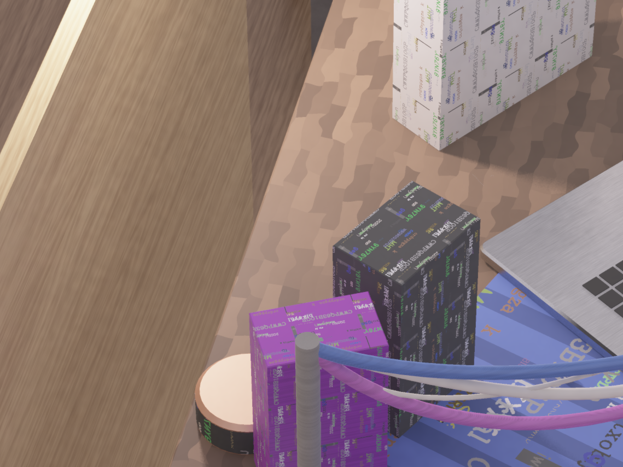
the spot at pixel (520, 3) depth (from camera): 2.4 metres
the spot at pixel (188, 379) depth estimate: 2.94 metres
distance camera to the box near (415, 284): 2.09 metres
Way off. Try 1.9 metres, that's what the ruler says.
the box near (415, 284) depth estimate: 1.9 metres
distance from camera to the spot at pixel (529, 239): 2.12 metres
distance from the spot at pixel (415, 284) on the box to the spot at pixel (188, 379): 0.81 metres
